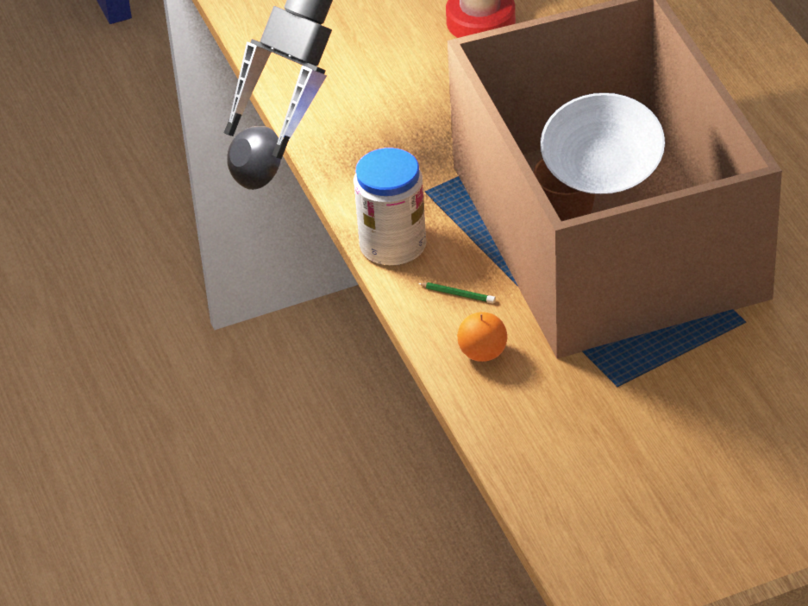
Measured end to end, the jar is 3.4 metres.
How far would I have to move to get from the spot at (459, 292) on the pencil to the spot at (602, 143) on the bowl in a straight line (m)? It comes to 0.27 metres.
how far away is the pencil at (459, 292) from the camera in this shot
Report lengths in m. The camera is 3.31 metres from the pencil at (459, 292).
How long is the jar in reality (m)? About 0.15 metres, going by the photo. Is 3.4 metres a typo?
